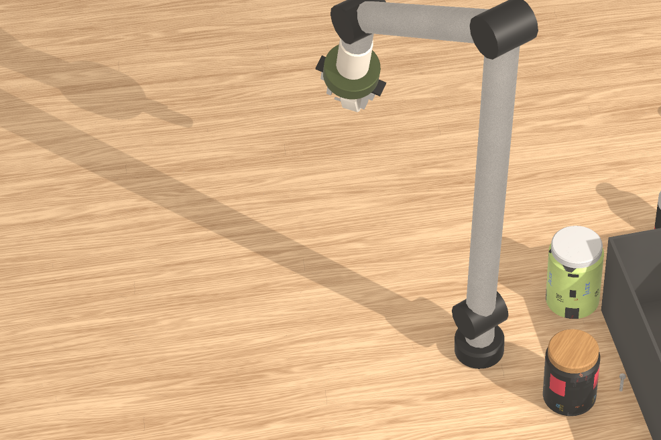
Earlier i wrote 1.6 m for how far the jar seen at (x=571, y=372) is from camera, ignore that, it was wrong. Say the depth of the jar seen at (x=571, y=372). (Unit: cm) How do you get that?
True span ~ 7.8 cm
Endpoints: (544, 370), (598, 374)
Span in pixels = sqrt((598 - 544)**2 + (374 - 370)**2) = 54 px
Focal length ~ 1680 px
Distance = focal length * true span / span in pixels = 1680 * 7.8 / 54 = 242.7 cm
